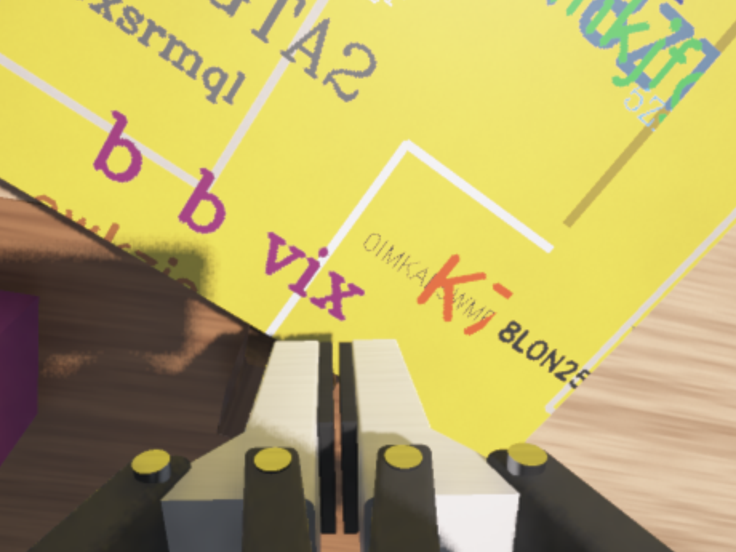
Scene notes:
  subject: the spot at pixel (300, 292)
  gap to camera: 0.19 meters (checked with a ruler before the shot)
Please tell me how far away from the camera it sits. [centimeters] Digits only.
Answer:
19
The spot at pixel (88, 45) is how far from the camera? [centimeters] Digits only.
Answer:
15.7
